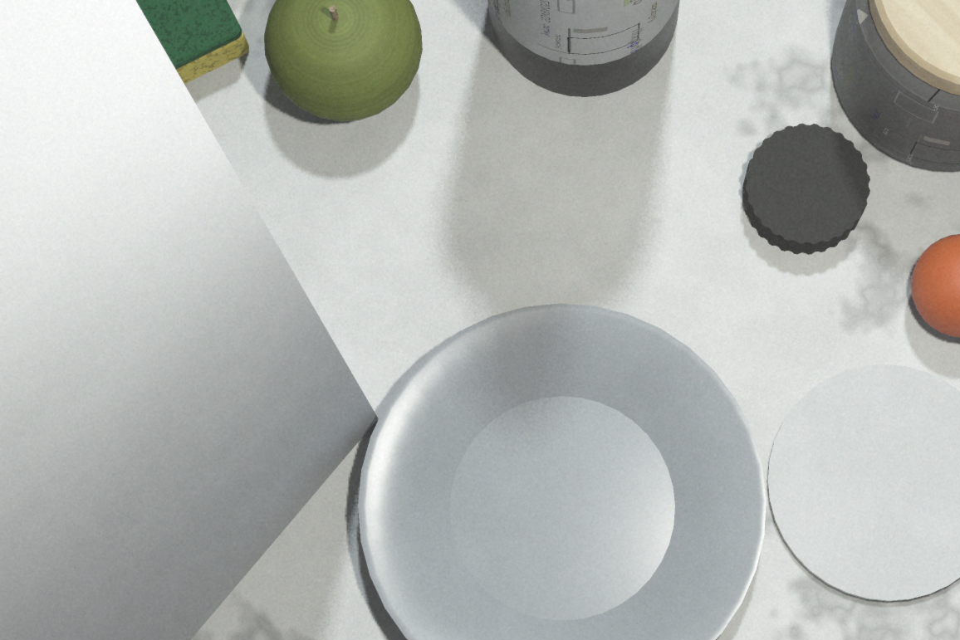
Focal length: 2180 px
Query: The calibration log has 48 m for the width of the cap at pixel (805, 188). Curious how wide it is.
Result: That 48 m doesn't fit this picture. I'd estimate 48 mm.
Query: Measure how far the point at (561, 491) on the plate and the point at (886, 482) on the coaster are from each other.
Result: 124 mm
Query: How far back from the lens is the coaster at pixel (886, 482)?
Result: I'd say 832 mm.
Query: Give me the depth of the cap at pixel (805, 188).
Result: About 841 mm.
